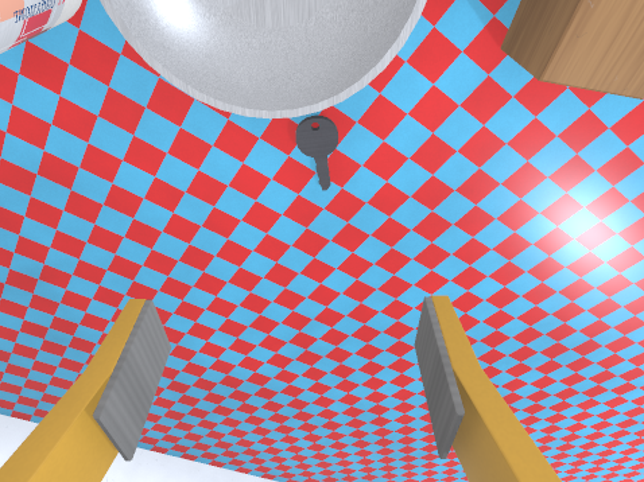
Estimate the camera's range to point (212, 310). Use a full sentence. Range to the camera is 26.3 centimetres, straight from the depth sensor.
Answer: Point (212, 310) has a depth from the camera of 26.3 centimetres.
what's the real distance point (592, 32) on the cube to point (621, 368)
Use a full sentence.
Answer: As the crow flies, point (592, 32) on the cube to point (621, 368) is 29.2 centimetres.
